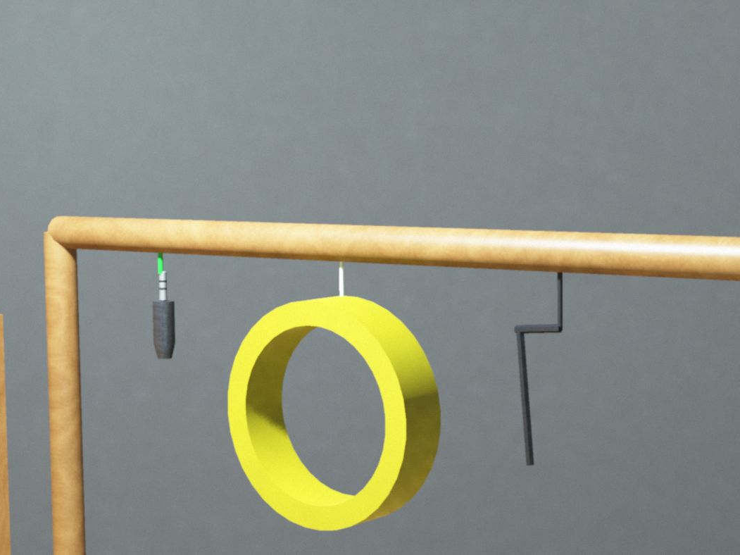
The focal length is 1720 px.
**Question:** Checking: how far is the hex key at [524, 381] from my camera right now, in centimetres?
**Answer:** 67.8

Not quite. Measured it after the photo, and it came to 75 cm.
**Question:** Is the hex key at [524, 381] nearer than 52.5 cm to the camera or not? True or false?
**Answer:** false

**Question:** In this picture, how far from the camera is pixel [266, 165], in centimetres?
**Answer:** 410.5

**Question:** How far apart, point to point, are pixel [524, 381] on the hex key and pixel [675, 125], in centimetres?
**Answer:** 359.5

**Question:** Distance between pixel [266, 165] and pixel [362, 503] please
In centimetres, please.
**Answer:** 335.3

